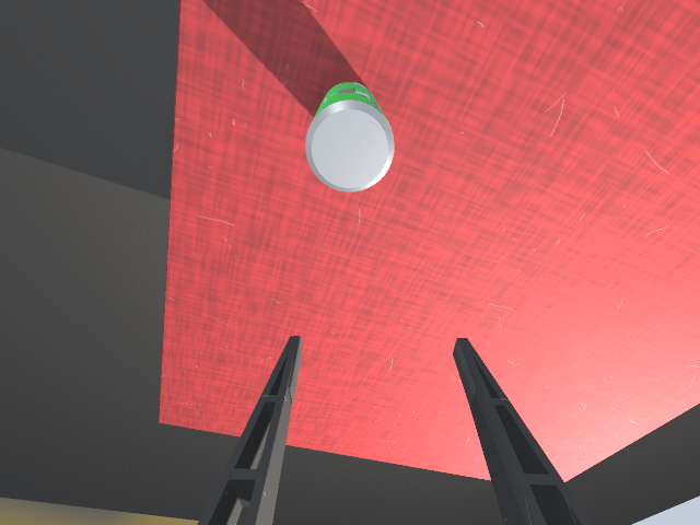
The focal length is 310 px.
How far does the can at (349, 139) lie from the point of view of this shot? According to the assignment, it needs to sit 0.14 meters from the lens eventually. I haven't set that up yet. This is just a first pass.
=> about 0.18 meters
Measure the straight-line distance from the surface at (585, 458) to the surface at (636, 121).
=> about 0.714 meters
